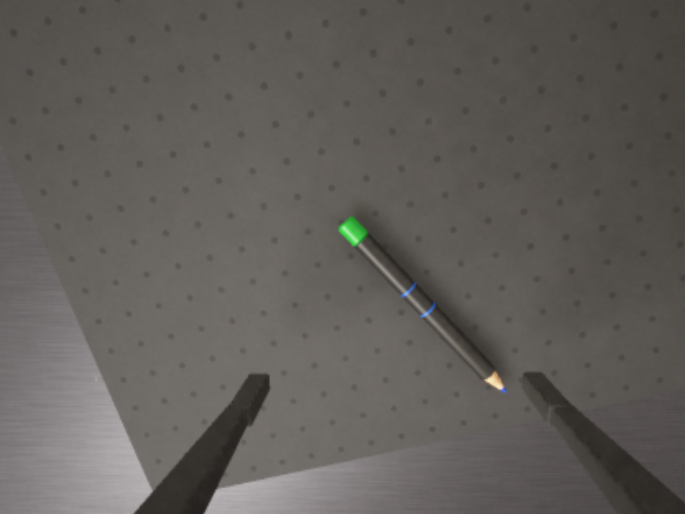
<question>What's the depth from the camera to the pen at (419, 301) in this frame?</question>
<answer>0.177 m</answer>
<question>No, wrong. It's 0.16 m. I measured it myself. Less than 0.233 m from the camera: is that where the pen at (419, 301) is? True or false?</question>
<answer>true</answer>
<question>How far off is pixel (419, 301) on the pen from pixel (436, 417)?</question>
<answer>0.06 m</answer>
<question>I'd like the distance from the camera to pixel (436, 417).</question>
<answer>0.177 m</answer>
